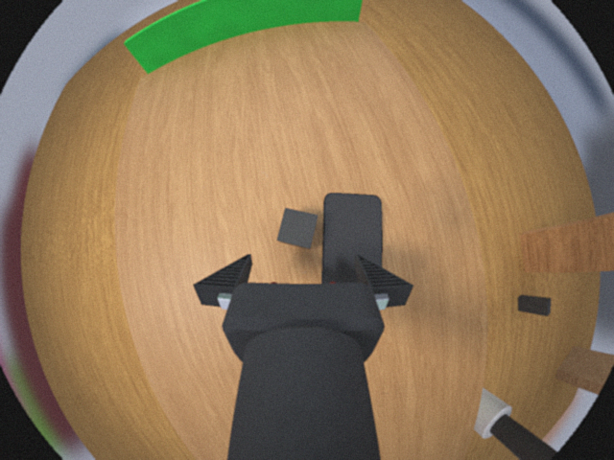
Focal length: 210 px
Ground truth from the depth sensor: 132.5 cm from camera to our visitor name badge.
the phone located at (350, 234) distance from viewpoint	22.7 cm
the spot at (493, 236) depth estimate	86.1 cm
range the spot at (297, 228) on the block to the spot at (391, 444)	38.1 cm
